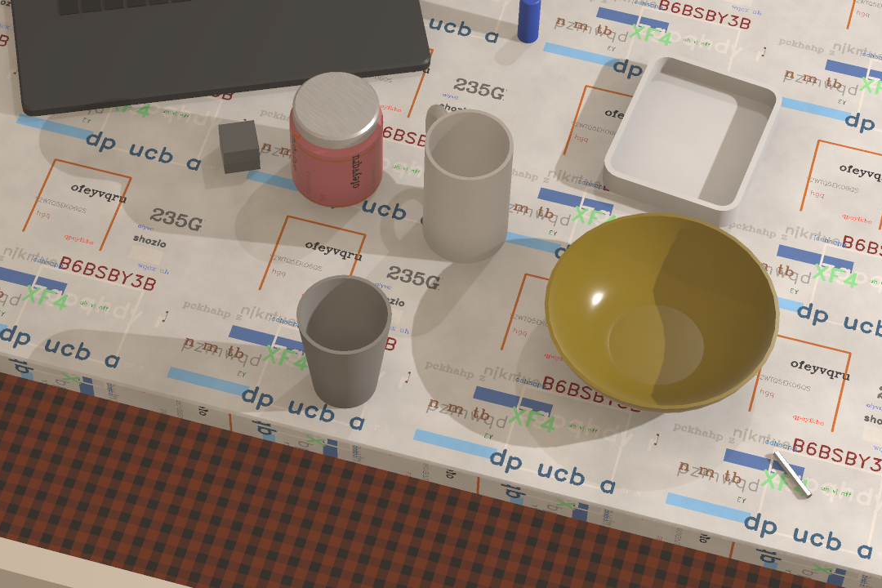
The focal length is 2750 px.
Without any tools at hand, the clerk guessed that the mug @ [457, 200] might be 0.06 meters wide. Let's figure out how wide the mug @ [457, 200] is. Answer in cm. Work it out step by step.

Depth: about 214.7 cm
Endpoints: (424, 183), (510, 186)
Apparent span = sqrt((510 - 424)^2 + (186 - 183)^2) = 86 px
Actual span = depth * apparent span / focal length = 214.7 * 86 / 2750 = 6.7 cm
